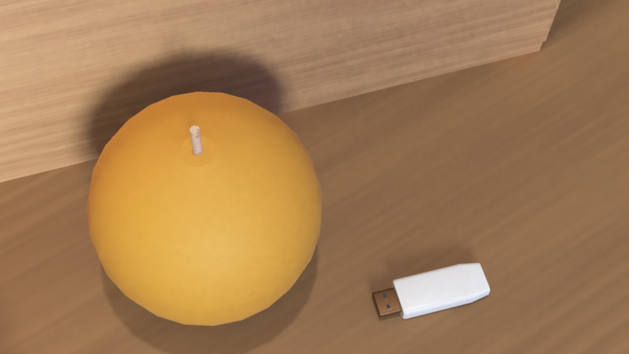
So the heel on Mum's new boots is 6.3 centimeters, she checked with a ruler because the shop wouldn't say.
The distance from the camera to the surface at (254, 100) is 32 centimeters.
